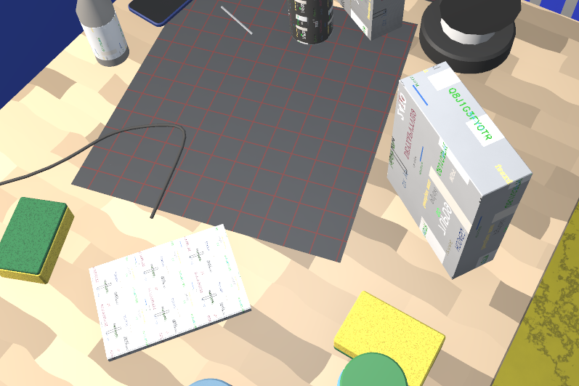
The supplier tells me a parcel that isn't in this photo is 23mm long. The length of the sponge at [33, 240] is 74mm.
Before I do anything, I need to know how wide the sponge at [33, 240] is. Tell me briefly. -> 52mm
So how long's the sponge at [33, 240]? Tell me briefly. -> From what you told me, 74mm.
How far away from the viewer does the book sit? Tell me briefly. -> It's 610mm away.
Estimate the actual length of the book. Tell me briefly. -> 125mm.
